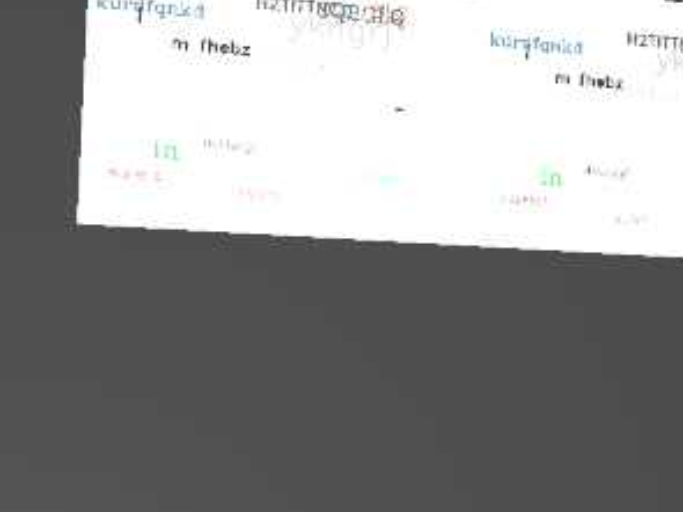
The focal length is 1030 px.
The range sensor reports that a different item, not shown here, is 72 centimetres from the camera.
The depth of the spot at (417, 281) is 33 centimetres.
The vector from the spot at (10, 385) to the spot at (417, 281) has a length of 12 centimetres.
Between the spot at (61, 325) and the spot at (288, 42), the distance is 11 centimetres.
